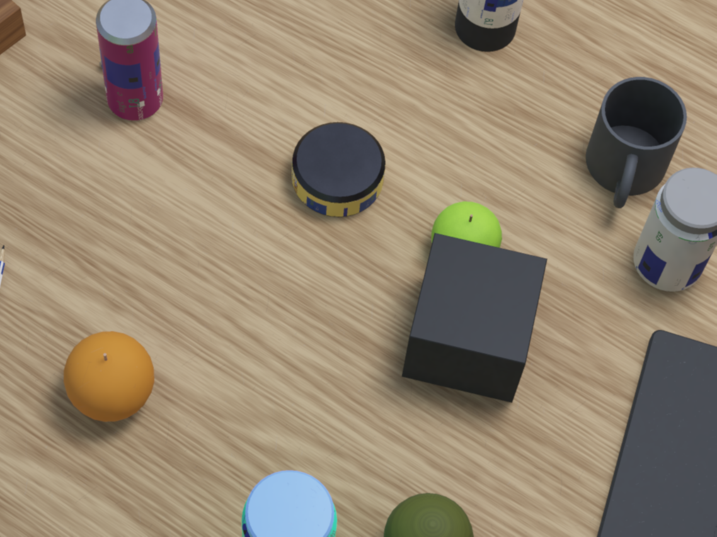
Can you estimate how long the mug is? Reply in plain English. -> Somewhere around 0.11 m.
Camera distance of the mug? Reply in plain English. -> The mug sits about 1.63 m away.
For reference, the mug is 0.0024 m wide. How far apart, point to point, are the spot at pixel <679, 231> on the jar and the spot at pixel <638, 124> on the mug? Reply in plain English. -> About 0.19 m.
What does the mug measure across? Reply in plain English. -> That 0.0024 m doesn't fit this picture. I'd estimate 0.08 m.
